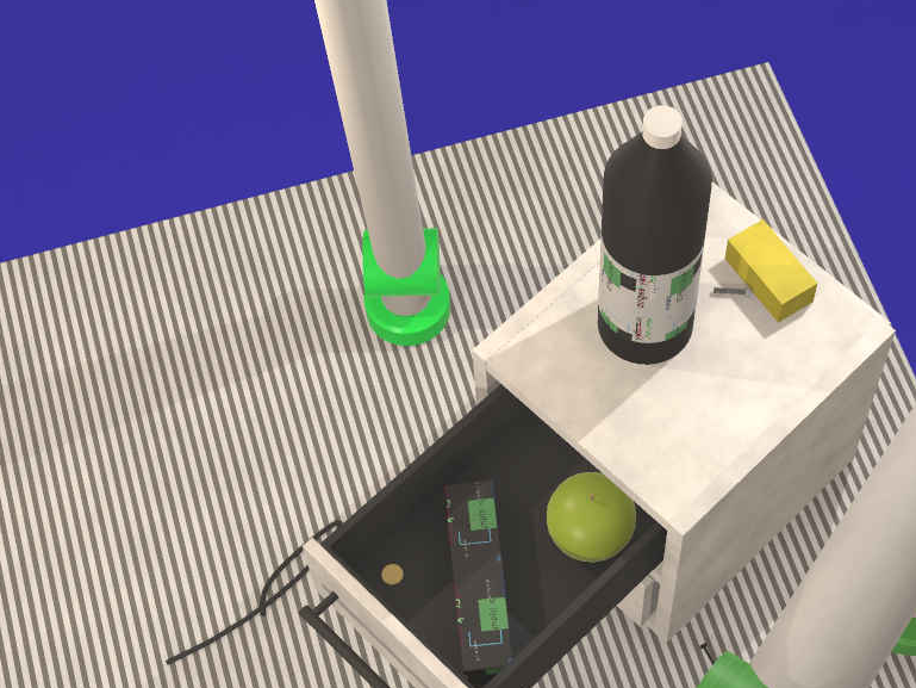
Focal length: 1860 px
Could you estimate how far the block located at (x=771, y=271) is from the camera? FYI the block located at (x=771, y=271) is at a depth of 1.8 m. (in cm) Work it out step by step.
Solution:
Depth = 180.0 cm (from the question)
So the depth is 180.0 cm.
